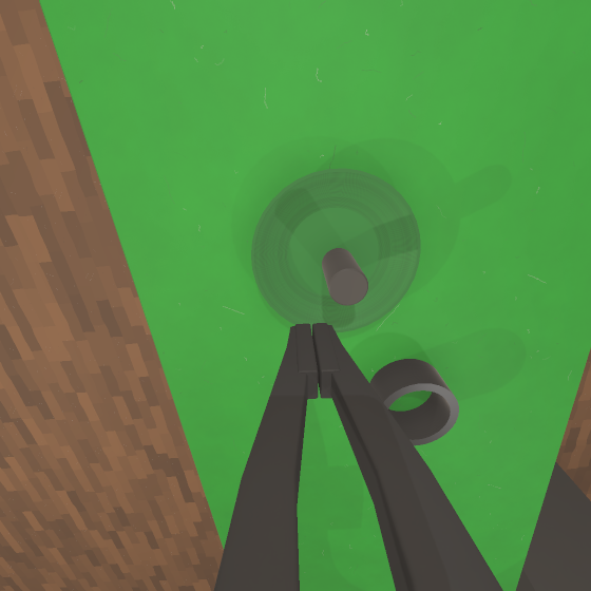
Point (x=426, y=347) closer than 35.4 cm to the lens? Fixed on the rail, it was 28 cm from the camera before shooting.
Yes
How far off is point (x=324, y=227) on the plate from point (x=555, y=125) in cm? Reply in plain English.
It comes to 17 cm.
